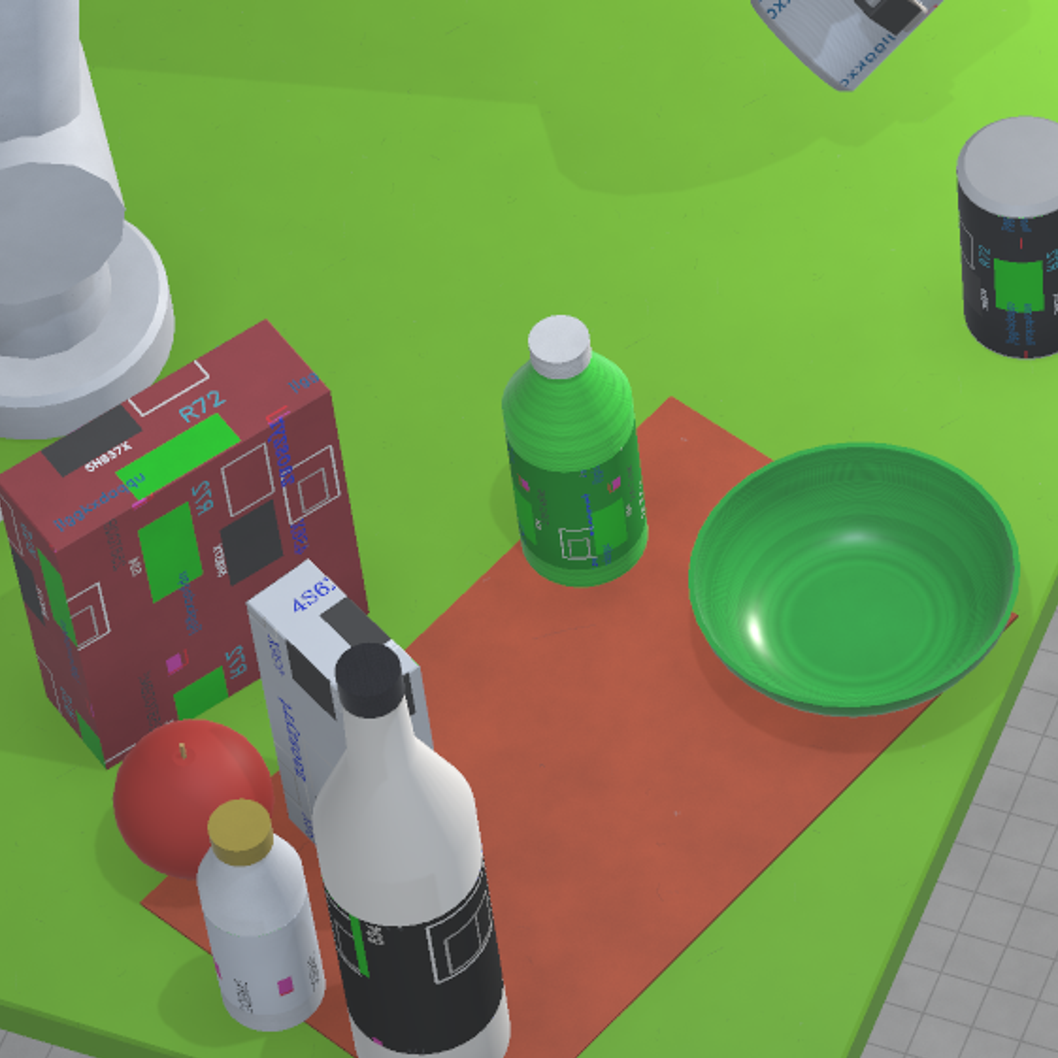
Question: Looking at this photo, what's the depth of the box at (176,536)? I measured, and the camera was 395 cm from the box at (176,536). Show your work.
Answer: Distance from the camera ≈ 395.0 cm, as given
Answer: 395.0 cm
